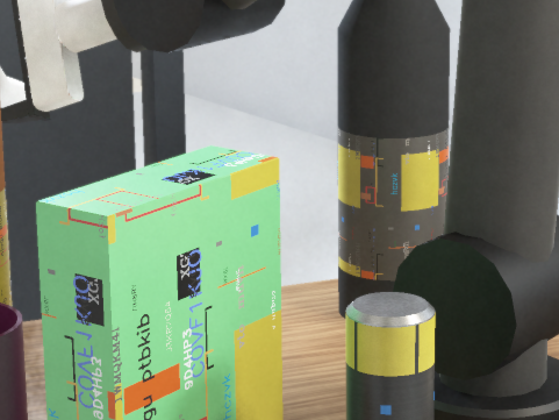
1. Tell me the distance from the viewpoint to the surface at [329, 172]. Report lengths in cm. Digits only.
477.3
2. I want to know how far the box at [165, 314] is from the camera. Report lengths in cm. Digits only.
102.2
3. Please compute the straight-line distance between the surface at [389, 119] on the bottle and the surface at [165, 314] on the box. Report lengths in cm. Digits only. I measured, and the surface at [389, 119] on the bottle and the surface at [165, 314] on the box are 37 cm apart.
37
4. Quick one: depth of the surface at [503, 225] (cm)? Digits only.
111.7
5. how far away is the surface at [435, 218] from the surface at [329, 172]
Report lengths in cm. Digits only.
341
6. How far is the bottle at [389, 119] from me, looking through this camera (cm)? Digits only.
133.4
